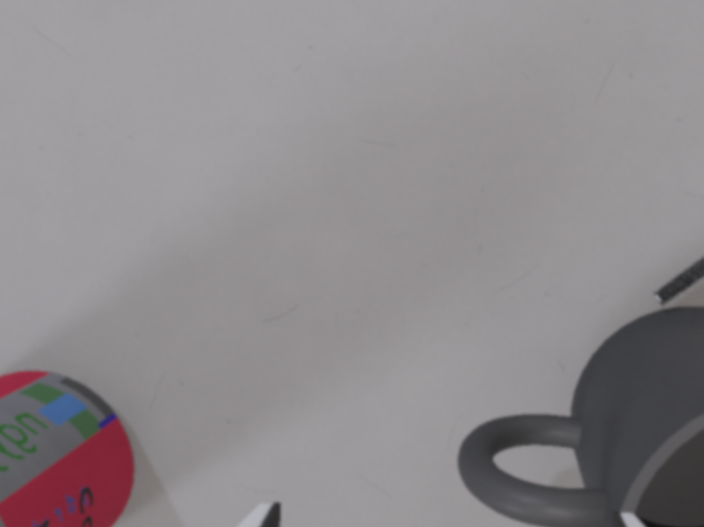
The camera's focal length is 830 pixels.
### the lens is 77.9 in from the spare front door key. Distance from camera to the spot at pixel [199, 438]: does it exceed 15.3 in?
no

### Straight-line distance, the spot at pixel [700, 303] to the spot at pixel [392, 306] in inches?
4 in

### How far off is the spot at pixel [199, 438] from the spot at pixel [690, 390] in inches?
6.9 in

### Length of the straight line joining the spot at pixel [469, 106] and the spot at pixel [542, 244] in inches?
2 in

